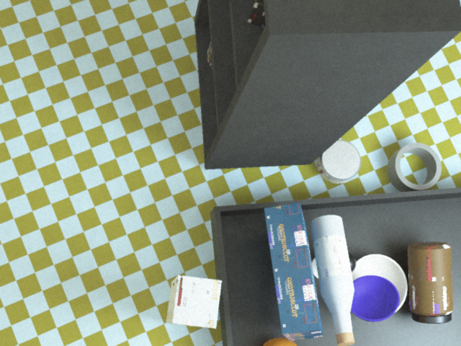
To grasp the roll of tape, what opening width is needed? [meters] 0.105 m
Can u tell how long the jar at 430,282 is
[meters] 0.151 m
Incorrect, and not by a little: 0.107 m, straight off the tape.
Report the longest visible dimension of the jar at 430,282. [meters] 0.107 m
